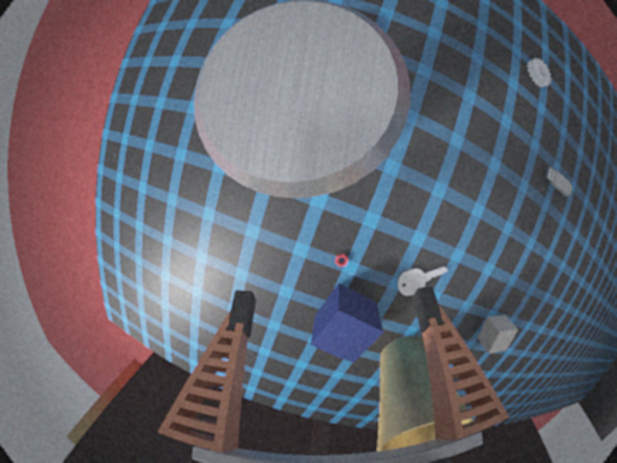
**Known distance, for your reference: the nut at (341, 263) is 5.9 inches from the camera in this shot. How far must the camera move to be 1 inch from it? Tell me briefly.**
That would be 4.9 inches.

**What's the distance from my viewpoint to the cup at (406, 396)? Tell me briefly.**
Measured from the camera, the cup at (406, 396) is 4.2 inches away.

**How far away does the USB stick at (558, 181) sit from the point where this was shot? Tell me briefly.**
In camera coordinates, the USB stick at (558, 181) has a depth of 4.1 inches.

